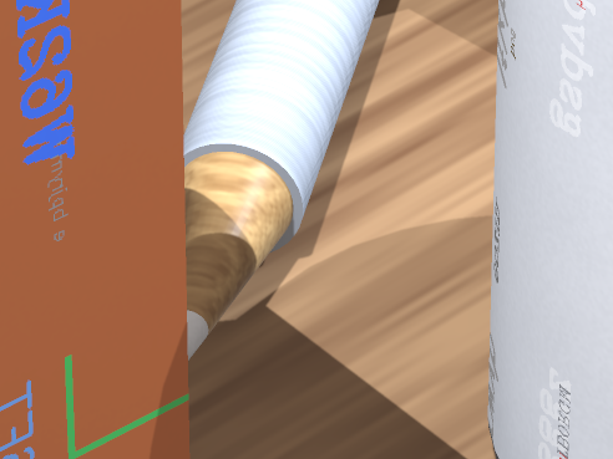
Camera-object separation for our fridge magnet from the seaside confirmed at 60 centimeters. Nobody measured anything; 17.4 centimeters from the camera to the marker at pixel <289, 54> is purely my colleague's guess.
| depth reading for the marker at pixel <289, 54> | 64.9 centimeters |
